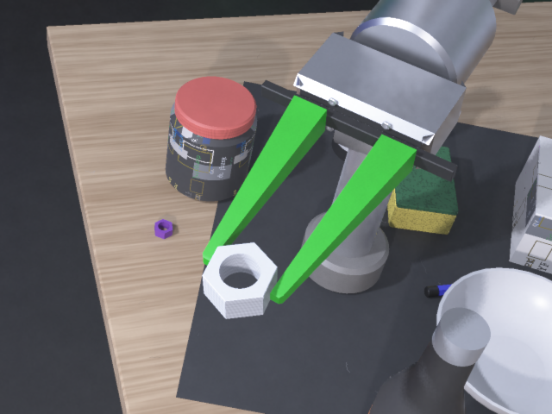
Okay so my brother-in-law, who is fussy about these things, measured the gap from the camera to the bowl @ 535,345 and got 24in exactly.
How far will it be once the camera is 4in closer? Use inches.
That comes to 20in.
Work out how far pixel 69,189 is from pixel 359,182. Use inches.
50in
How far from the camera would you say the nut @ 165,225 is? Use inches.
The depth is 25in.
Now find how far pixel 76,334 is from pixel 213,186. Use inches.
32in
